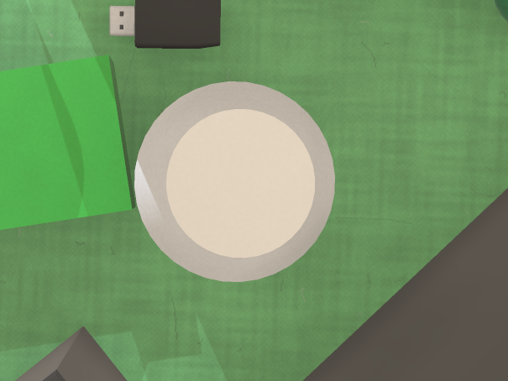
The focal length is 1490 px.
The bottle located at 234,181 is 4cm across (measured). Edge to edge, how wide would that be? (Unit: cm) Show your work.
Real size = 4.0 cm (given)
So the width is 4.0 cm.
